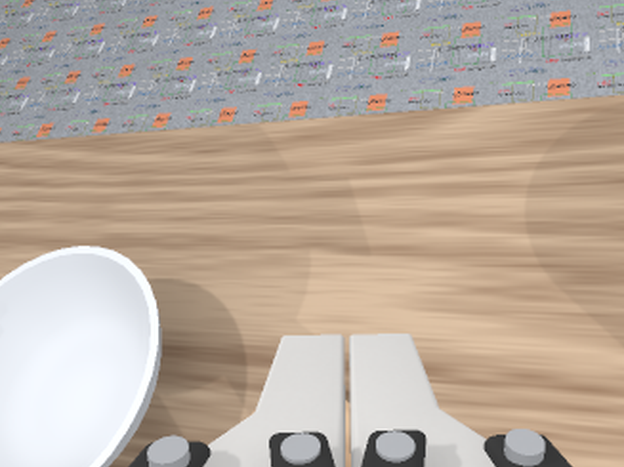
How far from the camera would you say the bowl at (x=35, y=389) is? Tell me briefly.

I'd say 253mm.

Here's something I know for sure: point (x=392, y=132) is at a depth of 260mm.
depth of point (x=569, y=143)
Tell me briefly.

Depth: 225mm.

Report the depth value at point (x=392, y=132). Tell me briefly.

Using the given value, 260mm.

